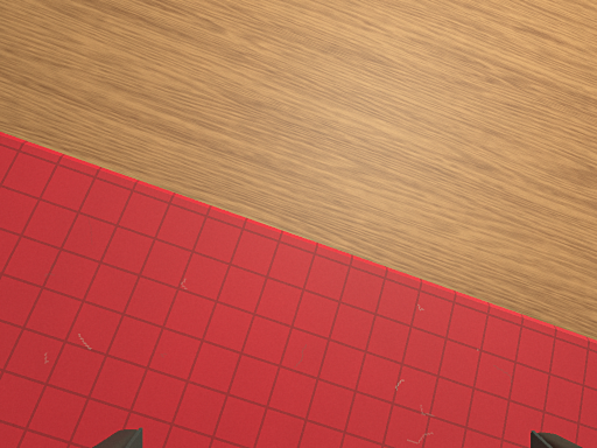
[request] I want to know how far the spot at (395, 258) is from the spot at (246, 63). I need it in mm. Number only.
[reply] 588
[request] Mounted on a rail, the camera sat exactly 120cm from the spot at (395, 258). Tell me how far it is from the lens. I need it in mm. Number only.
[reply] 1200
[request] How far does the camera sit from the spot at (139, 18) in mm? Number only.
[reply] 1260
